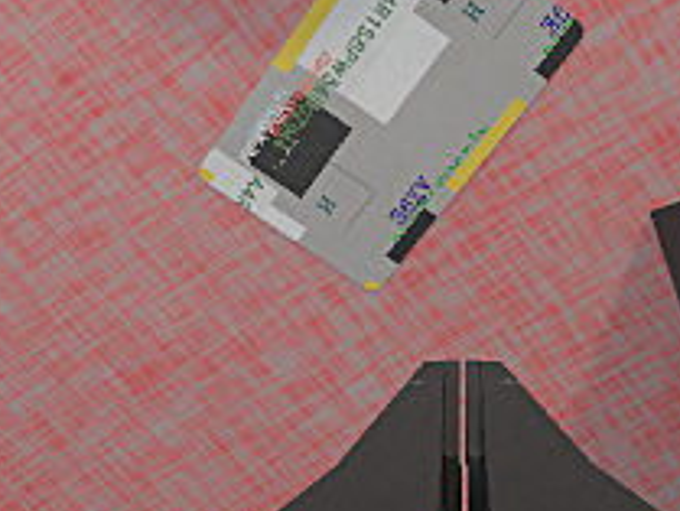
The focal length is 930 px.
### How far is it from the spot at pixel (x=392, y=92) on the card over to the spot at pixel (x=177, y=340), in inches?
About 3.5 inches.

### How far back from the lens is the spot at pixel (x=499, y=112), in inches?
I'd say 8.4 inches.

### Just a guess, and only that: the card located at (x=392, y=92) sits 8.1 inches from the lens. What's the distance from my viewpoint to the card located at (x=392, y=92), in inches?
Somewhere near 8.5 inches.

